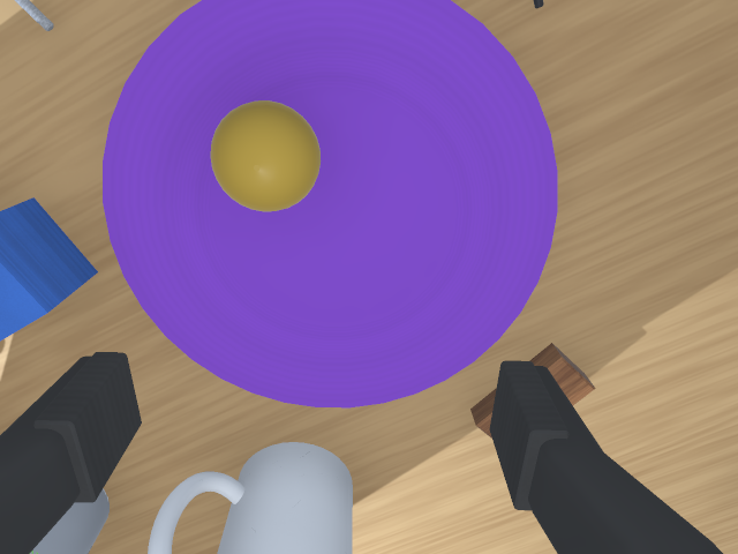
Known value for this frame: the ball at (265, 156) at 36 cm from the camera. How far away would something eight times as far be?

288 cm

